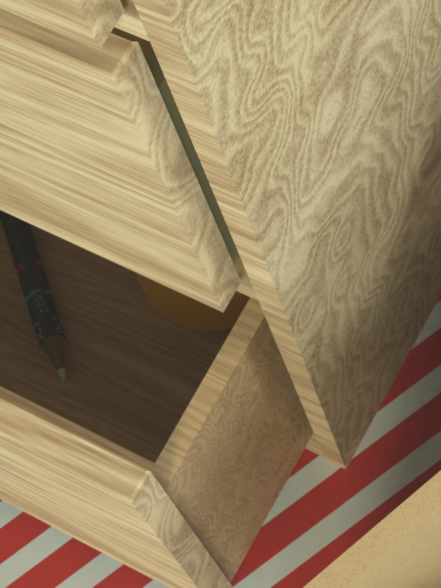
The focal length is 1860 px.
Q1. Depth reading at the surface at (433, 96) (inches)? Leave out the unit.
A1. 25.9

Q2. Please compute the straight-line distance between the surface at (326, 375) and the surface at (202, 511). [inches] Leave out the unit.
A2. 2.6

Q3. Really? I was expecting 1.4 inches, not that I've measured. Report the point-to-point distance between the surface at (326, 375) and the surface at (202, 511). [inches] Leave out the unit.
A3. 2.6

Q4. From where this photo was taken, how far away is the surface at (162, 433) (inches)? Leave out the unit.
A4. 30.2

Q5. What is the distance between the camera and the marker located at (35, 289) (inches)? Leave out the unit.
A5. 31.1

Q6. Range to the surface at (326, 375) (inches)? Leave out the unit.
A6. 26.8

